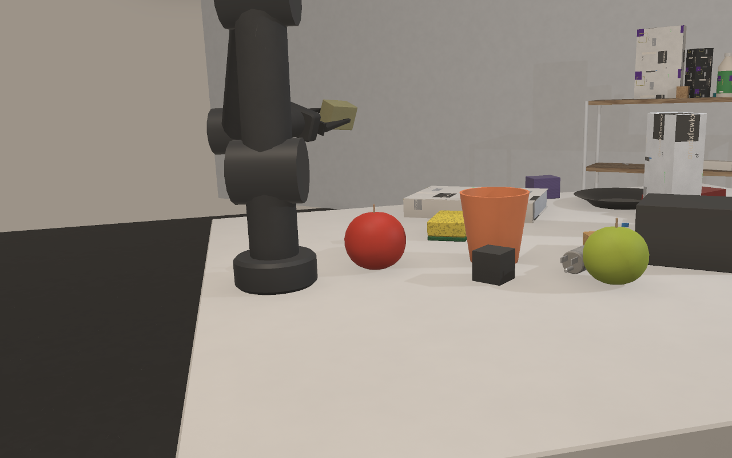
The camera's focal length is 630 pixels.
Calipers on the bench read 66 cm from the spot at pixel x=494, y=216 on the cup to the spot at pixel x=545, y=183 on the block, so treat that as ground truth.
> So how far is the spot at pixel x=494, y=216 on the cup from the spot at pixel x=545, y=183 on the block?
66 cm, as you mentioned.
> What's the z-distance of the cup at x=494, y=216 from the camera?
That's 96.2 cm.
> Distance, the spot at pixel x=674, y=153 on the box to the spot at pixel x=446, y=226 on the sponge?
It comes to 41.3 cm.
